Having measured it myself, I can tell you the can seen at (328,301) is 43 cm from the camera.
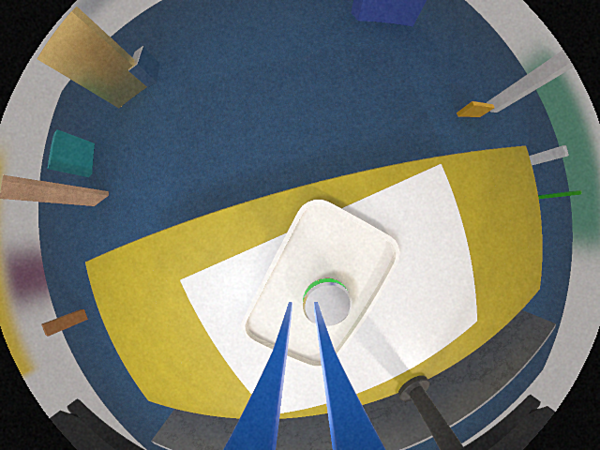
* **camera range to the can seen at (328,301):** 43 cm.
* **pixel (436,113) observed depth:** 137.6 cm.
